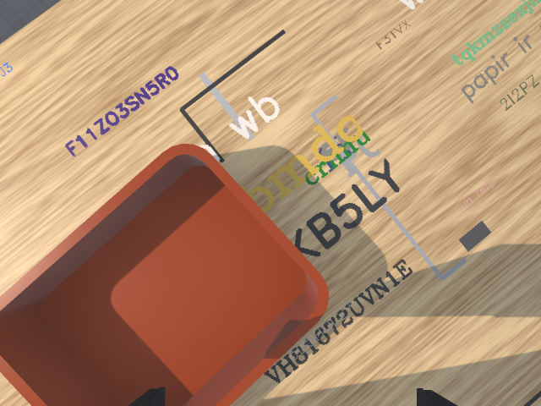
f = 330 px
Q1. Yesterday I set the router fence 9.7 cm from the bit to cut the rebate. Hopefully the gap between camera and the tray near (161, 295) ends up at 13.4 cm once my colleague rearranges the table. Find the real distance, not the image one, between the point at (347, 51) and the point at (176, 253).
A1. 14.3 cm

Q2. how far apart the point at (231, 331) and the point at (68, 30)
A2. 18.1 cm

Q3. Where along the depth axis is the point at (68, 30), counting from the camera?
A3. 17.6 cm

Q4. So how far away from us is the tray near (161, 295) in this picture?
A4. 17.1 cm

